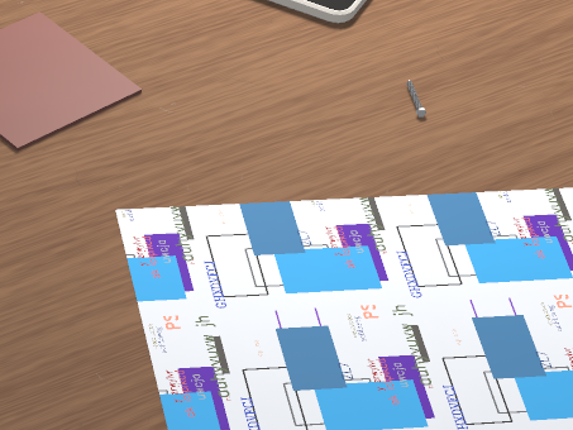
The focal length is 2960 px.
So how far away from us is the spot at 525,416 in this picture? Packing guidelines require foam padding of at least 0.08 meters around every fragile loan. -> 1.36 meters
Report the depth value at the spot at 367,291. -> 1.42 meters
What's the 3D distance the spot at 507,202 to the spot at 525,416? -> 0.15 meters
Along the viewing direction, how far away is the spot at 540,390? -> 1.38 meters
